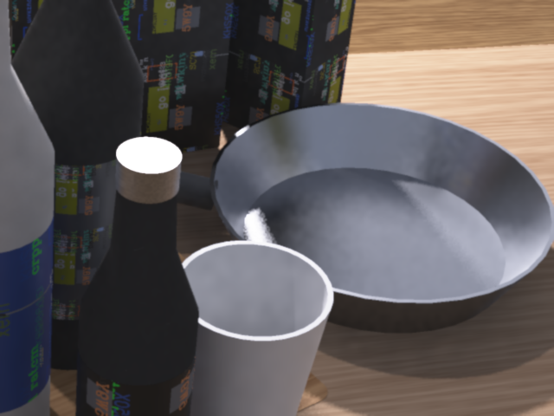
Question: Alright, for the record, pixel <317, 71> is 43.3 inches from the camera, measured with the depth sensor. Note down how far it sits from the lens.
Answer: 43.3 inches

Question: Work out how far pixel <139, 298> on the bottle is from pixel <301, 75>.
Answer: 16.5 inches

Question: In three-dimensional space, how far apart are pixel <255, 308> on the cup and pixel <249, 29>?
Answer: 11.8 inches

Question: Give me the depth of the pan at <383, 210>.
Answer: 42 inches

